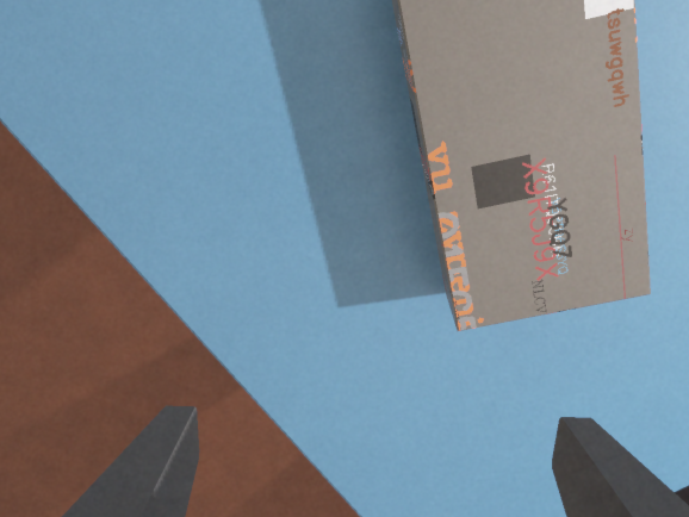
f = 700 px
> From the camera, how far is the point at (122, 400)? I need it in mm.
1337 millimeters
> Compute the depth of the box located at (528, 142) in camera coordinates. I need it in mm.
258 millimeters
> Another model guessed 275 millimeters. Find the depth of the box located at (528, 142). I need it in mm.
258 millimeters
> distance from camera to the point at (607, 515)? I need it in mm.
135 millimeters
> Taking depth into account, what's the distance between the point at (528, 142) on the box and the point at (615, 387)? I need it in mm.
151 millimeters
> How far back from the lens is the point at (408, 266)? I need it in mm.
318 millimeters
